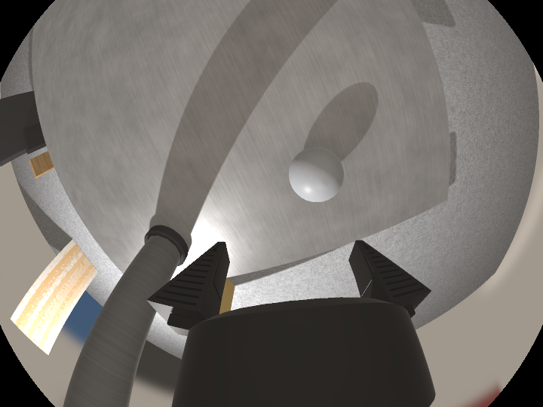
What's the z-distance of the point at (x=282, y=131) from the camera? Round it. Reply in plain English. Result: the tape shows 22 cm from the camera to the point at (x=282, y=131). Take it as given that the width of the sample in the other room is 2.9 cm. 22 cm, going by the figure you gave.
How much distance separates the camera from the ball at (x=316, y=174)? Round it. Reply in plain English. Depth: 18 cm.
